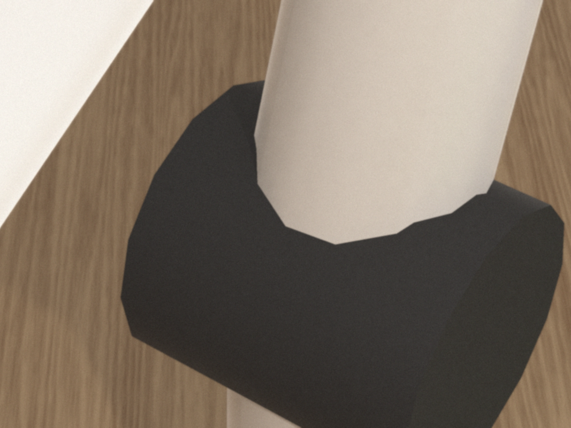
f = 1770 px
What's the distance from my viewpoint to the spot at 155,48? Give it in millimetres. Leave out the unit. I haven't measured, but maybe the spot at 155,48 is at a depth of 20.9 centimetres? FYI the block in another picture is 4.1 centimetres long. 1053
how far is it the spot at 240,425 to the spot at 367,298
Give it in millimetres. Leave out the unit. 105
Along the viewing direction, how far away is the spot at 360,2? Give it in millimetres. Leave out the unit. 535
